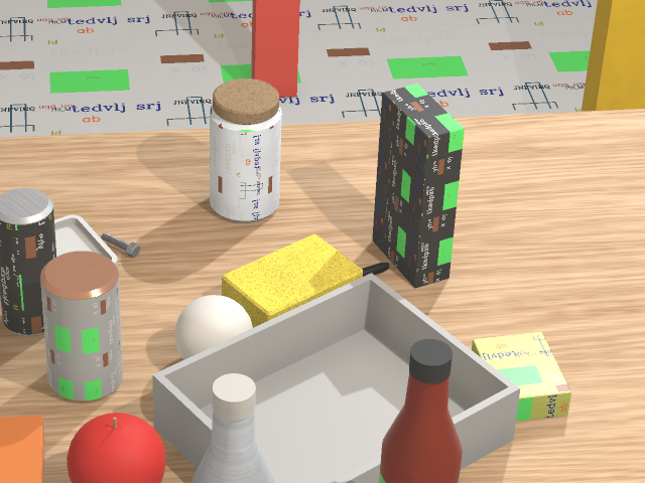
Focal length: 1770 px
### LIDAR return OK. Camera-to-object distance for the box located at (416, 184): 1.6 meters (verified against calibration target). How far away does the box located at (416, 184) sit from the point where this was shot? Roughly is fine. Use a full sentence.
The z-distance from the camera to the box located at (416, 184) is 1.6 meters.

